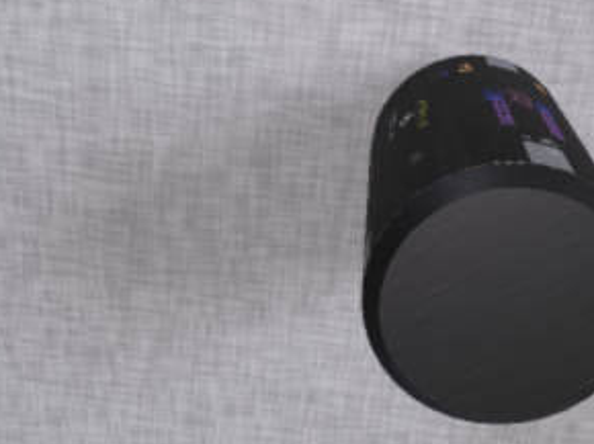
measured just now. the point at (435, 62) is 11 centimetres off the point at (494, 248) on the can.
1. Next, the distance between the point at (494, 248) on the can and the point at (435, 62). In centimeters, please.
11 centimetres
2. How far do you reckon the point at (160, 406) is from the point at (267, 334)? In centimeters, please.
5 centimetres
